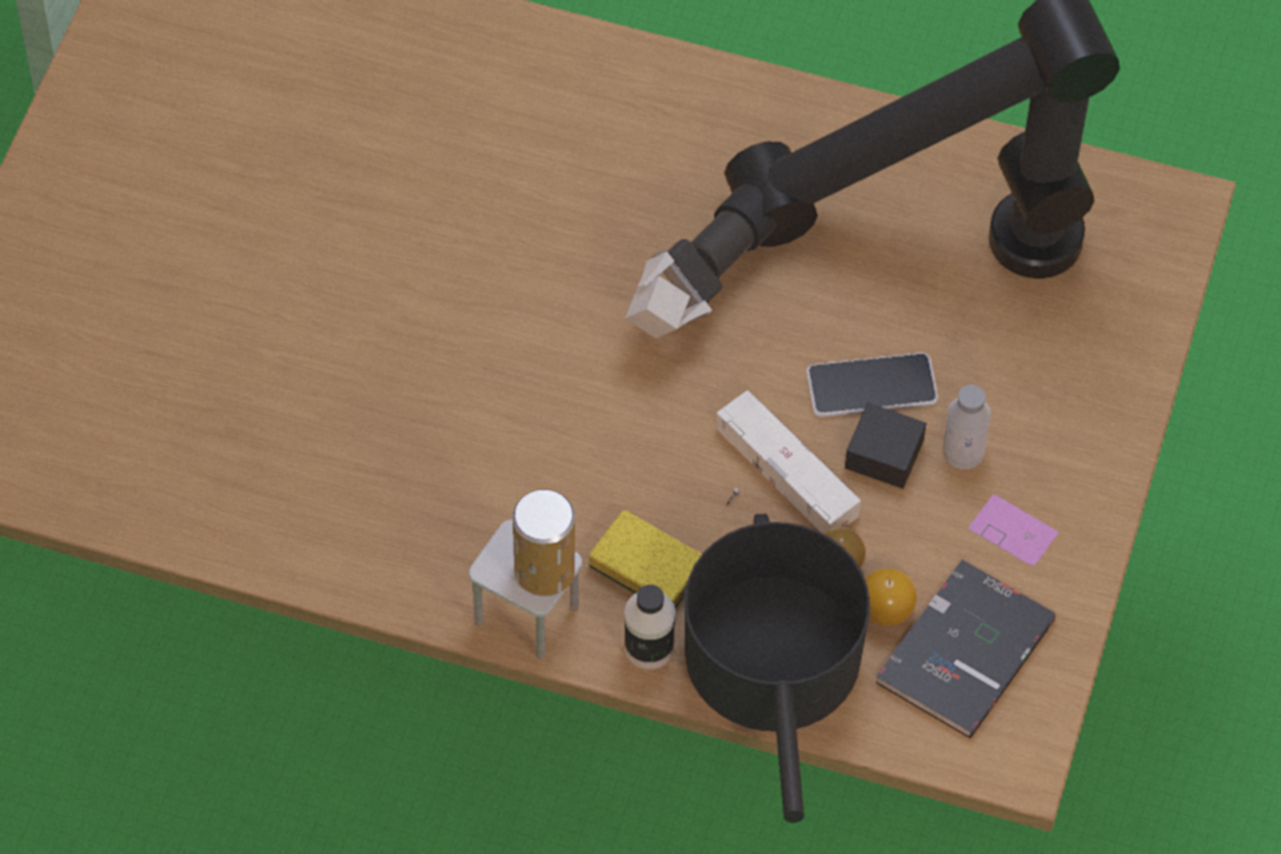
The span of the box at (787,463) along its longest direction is 0.2 meters.
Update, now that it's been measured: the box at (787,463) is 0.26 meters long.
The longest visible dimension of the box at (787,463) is 0.26 meters.
